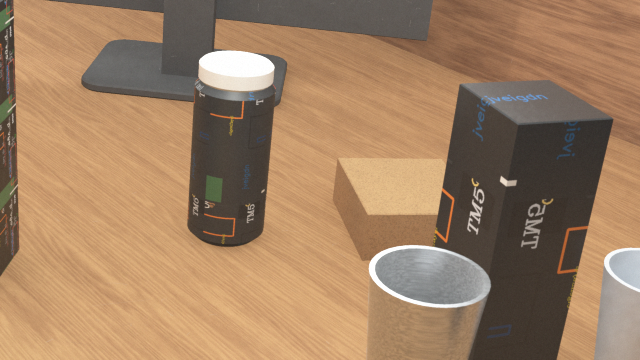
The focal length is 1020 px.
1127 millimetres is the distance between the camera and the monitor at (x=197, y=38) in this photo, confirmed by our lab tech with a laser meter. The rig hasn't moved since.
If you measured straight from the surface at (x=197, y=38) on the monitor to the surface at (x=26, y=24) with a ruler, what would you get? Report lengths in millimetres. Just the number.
293
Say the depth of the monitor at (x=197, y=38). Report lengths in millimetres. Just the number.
1127
